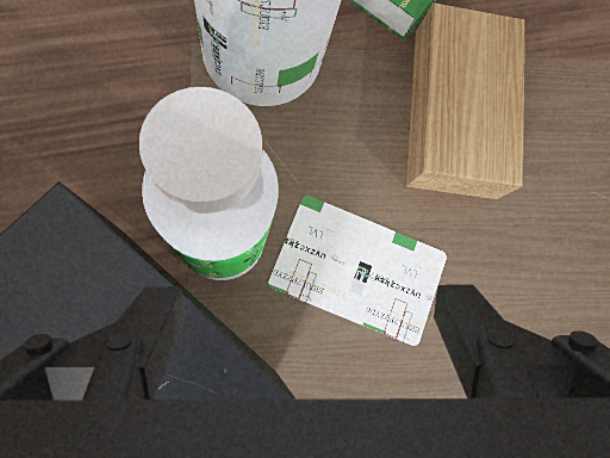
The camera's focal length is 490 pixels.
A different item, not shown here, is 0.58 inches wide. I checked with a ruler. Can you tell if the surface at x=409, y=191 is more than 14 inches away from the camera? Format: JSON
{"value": false}
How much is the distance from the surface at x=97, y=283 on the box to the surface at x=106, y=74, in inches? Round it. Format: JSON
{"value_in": 6}
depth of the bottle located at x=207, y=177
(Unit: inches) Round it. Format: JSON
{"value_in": 5}
